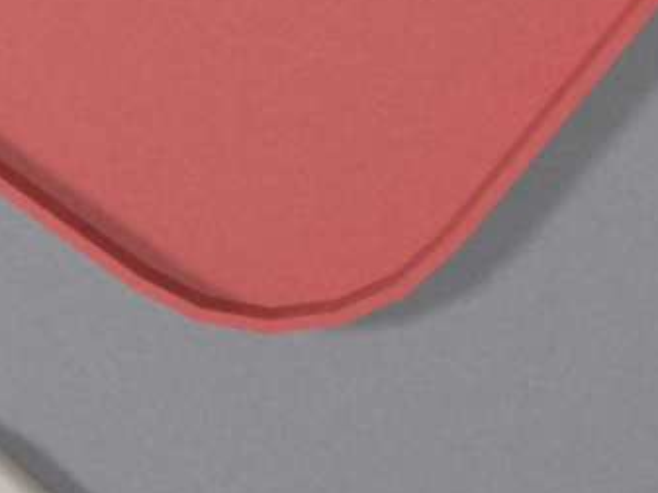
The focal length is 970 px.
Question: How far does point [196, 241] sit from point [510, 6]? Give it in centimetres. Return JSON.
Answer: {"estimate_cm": 6.8}

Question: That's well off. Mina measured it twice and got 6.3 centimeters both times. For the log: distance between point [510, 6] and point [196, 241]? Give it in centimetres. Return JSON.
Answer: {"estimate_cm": 6.3}

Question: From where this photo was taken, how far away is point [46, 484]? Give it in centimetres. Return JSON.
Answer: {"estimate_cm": 17.6}

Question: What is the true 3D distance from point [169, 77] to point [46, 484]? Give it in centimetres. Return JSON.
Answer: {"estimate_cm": 7.7}

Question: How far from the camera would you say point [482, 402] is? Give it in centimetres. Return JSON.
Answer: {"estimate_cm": 17.1}

